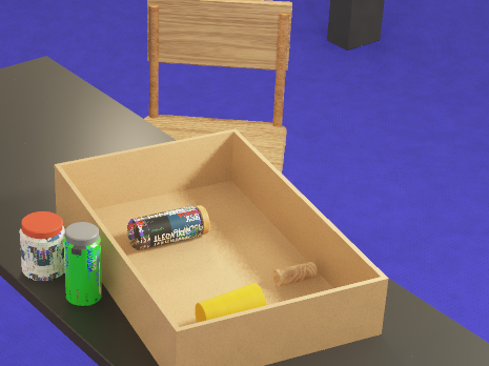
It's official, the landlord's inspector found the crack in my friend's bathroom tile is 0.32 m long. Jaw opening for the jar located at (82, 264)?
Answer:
0.06 m.
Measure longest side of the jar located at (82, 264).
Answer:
0.16 m.
